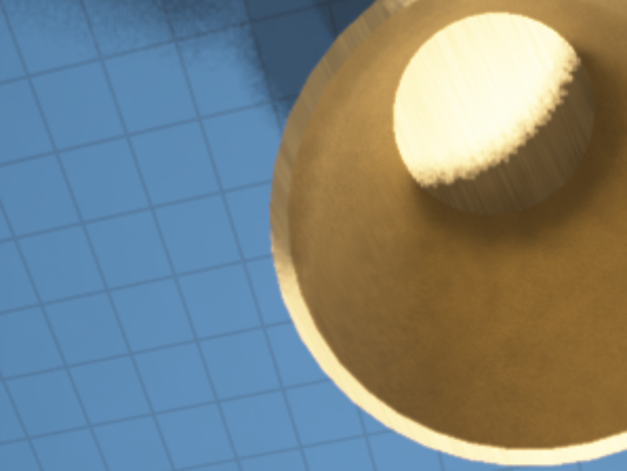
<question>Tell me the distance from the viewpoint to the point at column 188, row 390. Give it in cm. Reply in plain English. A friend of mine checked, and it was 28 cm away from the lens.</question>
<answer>The point at column 188, row 390 is at a depth of 28 centimeters.</answer>
